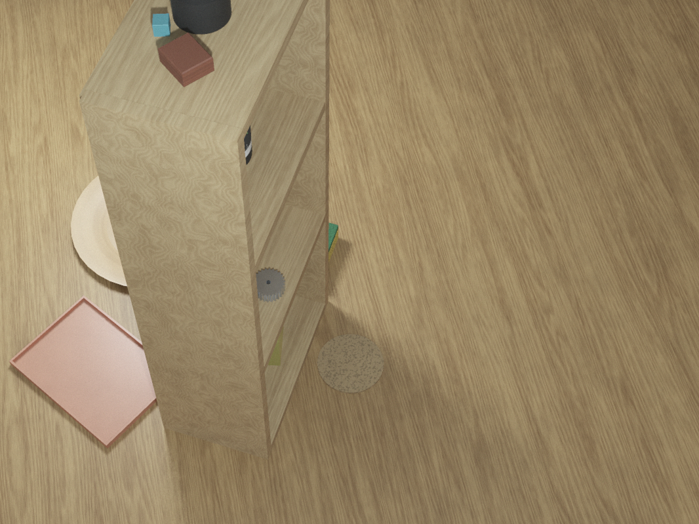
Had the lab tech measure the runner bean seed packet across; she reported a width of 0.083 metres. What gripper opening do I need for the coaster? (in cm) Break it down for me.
Depth: about 176.8 cm
Opposite edges: (317, 363), (383, 363)
Size in pixels = 383 - 317 = 66 px
Focal length: about 1170 px
Real size = depth * size in pixels / focal length = 176.8 * 66 / 1170 = 10.0 cm
